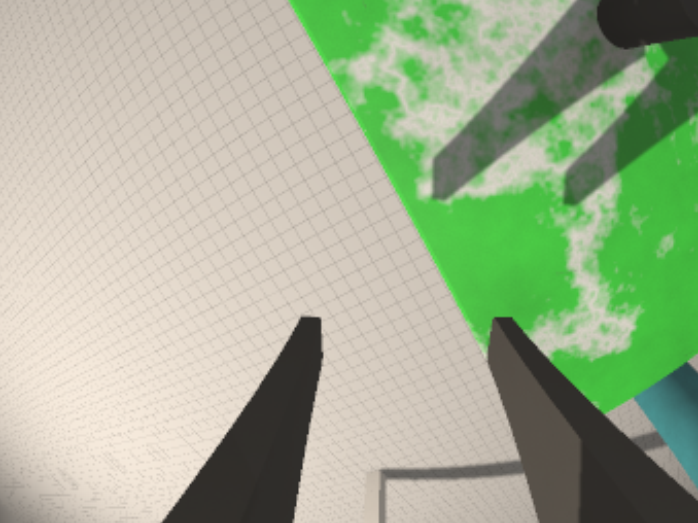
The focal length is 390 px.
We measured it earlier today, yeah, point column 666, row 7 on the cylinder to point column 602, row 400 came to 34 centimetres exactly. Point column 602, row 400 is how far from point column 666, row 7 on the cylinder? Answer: 34 centimetres
